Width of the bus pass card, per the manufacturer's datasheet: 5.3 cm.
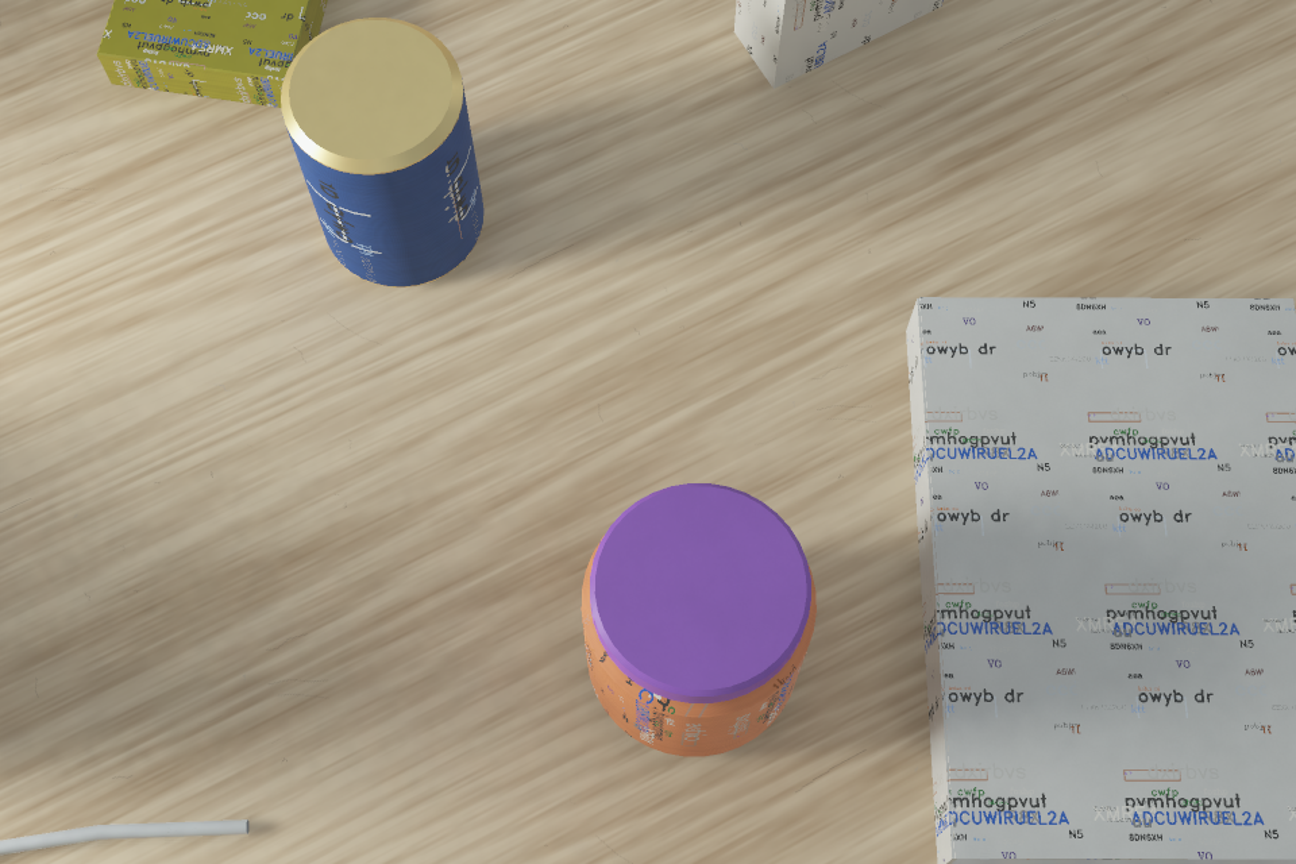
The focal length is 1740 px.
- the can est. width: 7 cm
